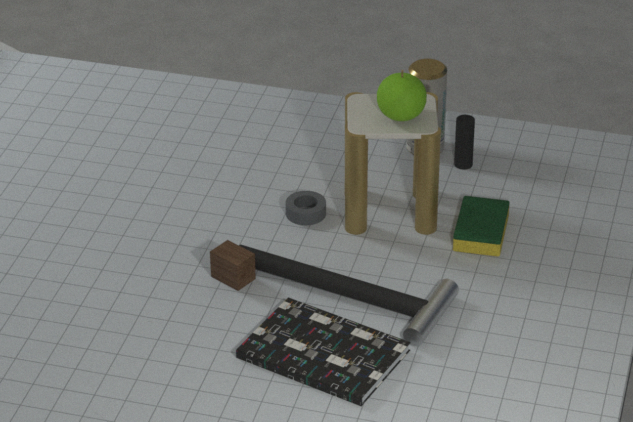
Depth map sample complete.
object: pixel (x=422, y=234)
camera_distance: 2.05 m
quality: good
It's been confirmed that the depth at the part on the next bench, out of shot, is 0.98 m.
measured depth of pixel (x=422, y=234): 2.05 m
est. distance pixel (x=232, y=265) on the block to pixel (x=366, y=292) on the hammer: 0.15 m
